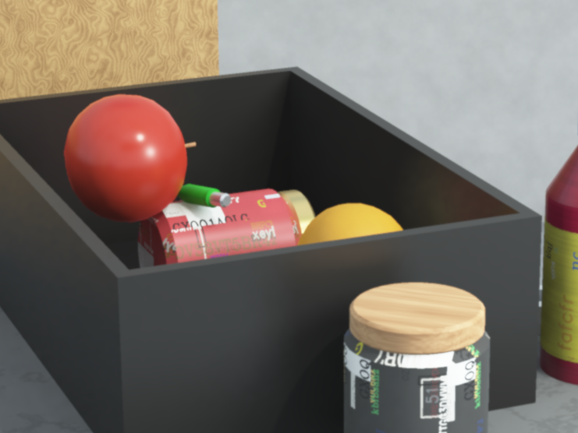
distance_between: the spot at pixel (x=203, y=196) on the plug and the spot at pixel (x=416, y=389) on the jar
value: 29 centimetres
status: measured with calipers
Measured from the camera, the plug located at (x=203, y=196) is 130 centimetres away.
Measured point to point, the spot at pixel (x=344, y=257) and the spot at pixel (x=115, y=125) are 22 centimetres apart.
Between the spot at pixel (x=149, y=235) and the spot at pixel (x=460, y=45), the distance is 245 centimetres.
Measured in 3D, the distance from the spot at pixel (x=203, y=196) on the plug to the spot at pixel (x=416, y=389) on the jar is 29 centimetres.
